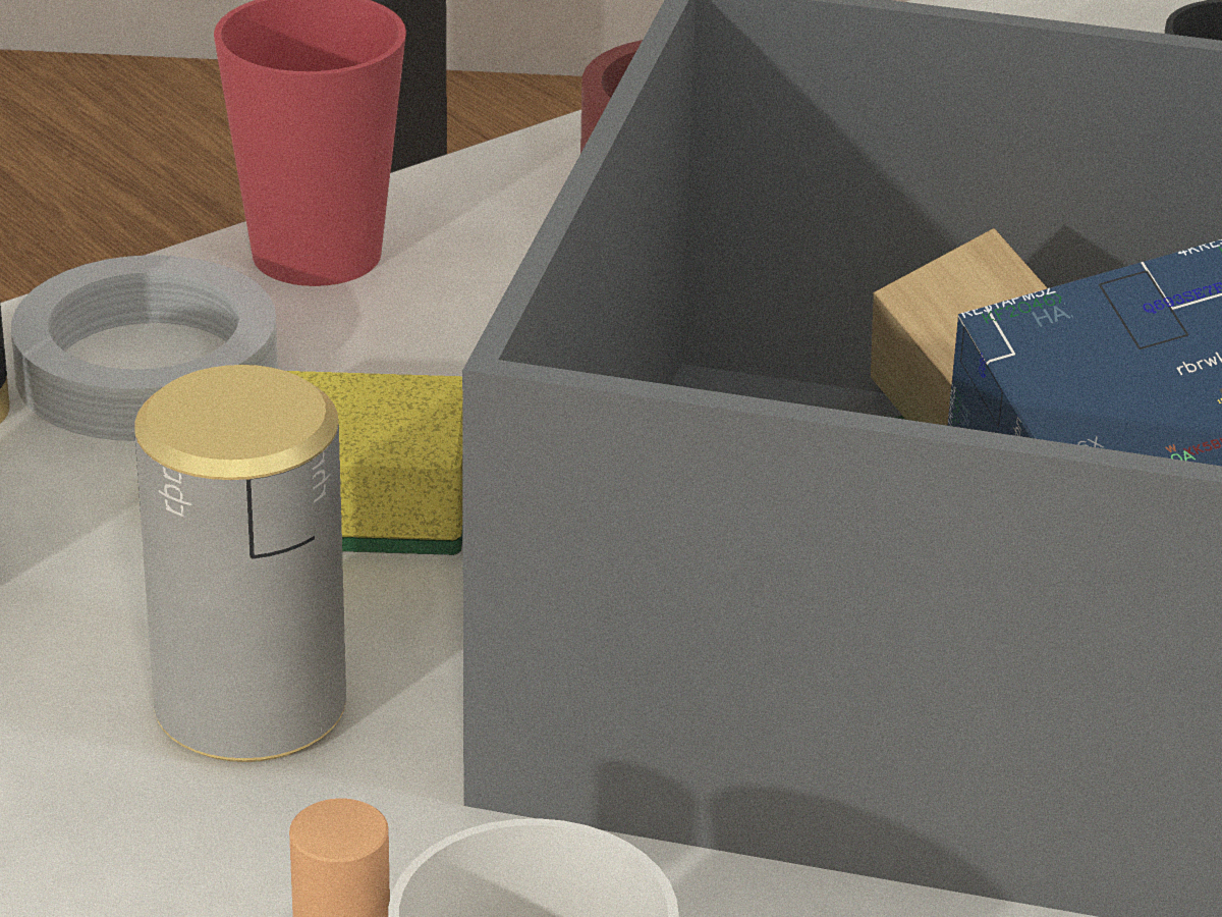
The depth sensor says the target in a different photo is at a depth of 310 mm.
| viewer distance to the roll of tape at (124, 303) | 1308 mm |
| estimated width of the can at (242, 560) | 65 mm |
